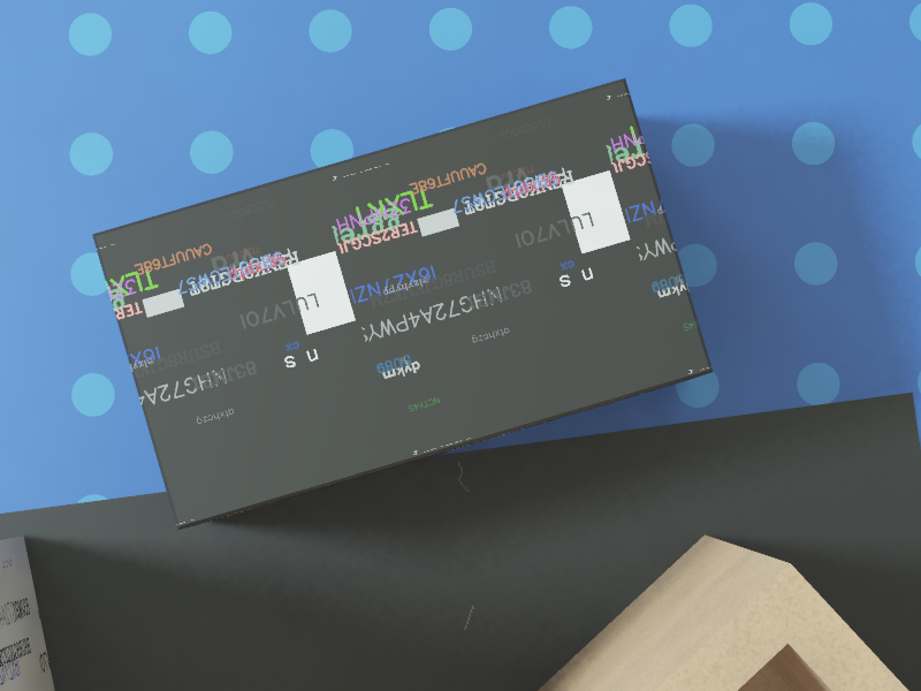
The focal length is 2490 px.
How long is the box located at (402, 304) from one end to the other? 131 mm.
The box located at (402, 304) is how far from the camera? 587 mm.
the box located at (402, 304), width 72 mm.
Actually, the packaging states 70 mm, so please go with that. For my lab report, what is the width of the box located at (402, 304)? 70 mm.
